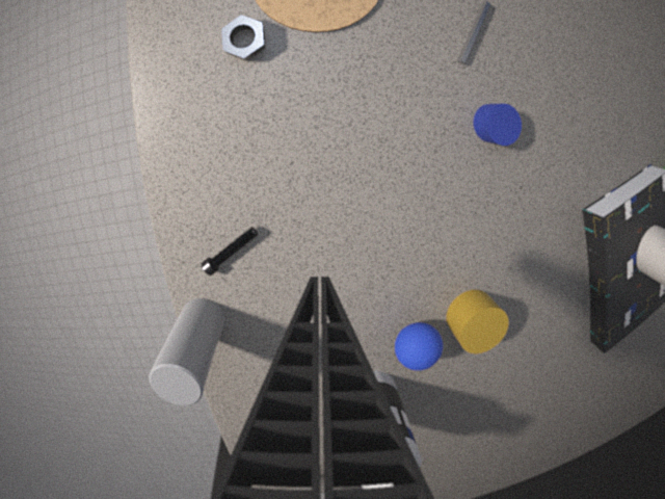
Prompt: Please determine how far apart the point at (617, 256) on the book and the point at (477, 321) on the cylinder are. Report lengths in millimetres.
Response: 166

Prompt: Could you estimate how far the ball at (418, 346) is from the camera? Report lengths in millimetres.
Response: 250

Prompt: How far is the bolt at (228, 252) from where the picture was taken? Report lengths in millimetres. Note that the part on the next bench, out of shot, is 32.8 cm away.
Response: 236

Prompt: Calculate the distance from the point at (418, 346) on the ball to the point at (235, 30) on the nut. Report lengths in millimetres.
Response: 257

